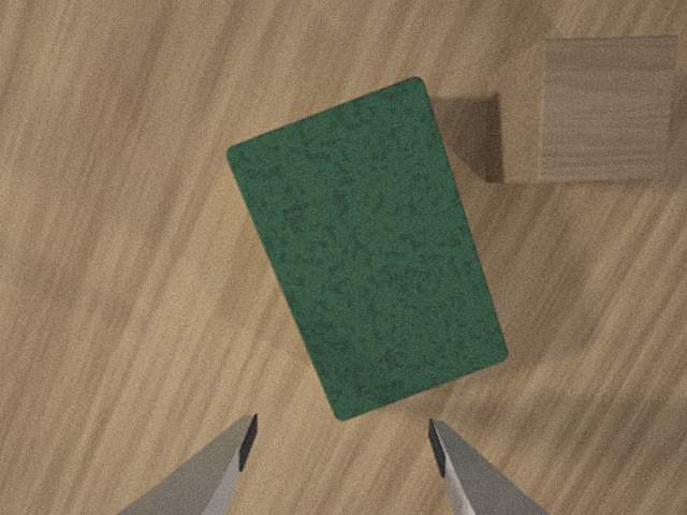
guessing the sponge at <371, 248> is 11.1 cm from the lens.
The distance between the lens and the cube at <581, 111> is 13.3 cm.
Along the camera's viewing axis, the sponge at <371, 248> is 14.9 cm out.
